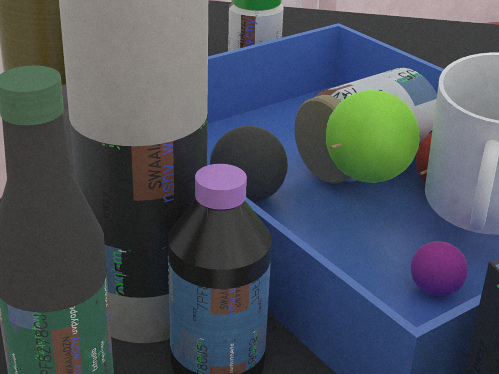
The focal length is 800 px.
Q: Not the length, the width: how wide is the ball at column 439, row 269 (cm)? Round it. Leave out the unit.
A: 4
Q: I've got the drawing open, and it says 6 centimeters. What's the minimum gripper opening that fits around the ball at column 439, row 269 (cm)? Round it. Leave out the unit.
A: 6
